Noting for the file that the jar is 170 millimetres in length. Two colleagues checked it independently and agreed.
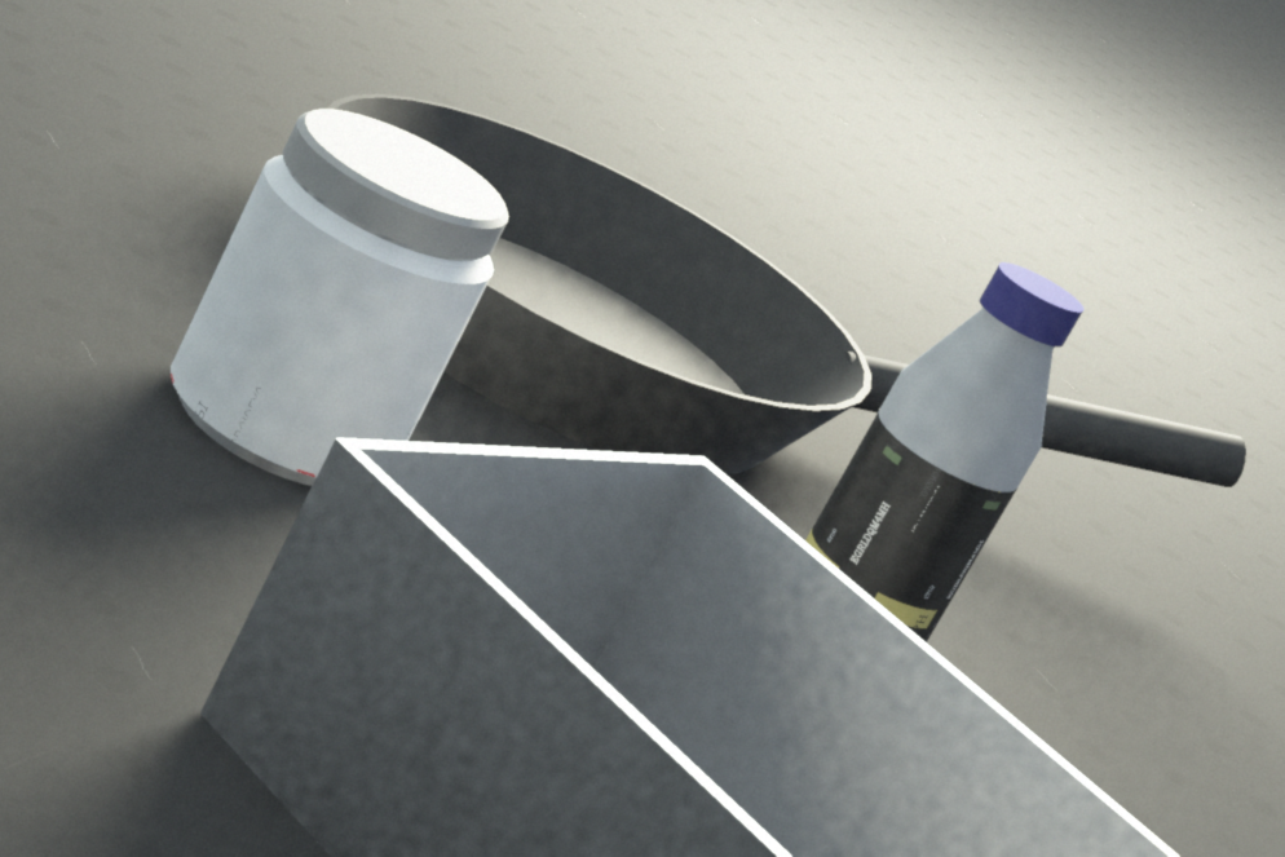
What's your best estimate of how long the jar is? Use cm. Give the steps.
Actual size ≈ 17.0 cm (from the question)
Answer: 17.0 cm
